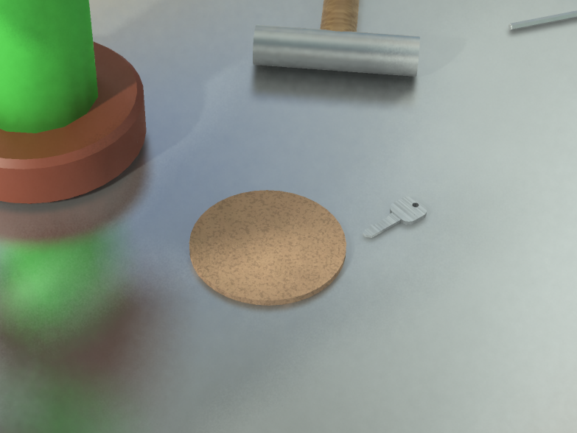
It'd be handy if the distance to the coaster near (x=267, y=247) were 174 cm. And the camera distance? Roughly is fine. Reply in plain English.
The distance from the camera to the coaster near (x=267, y=247) is 73 cm.

